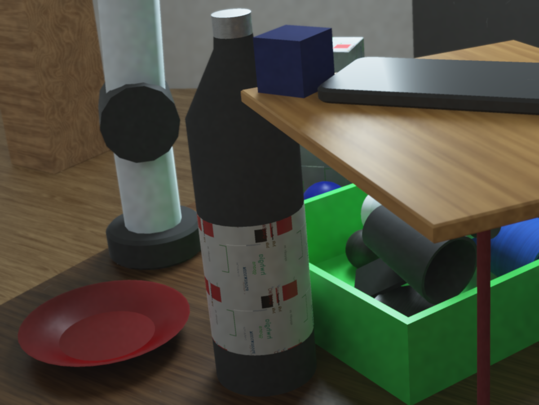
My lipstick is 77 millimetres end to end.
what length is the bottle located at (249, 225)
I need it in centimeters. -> 31.6
